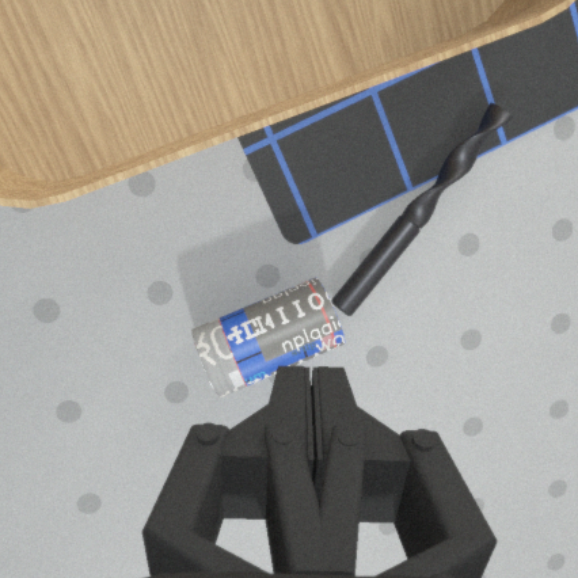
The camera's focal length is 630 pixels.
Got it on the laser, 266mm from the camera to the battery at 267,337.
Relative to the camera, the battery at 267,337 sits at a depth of 266mm.
